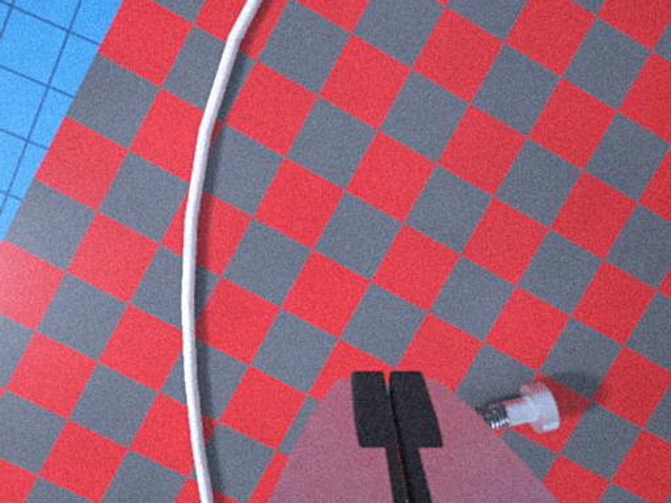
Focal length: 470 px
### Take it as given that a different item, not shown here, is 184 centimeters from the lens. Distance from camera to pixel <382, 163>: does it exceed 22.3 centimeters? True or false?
false

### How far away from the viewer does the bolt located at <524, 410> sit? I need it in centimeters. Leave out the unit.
18.6

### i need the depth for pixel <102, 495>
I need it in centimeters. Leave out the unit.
19.5

